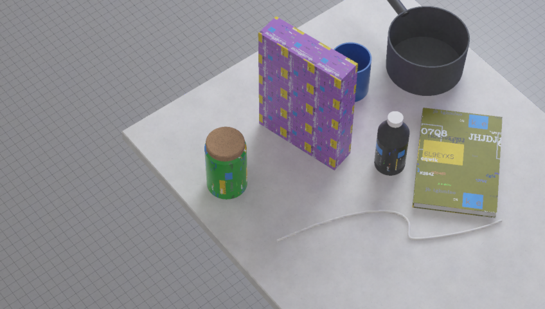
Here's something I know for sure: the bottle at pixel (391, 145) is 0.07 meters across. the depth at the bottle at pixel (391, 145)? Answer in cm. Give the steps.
Actual size: about 7.0 cm (as stated)
Edges: (376, 141), (407, 145)
Apparent size = sqrt((407 - 376)^2 + (145 - 141)^2) = 31 px
Focal length: about 1290 px
Depth = focal length * actual size / apparent size = 1290 * 7.0 / 31 = 291.3 cm
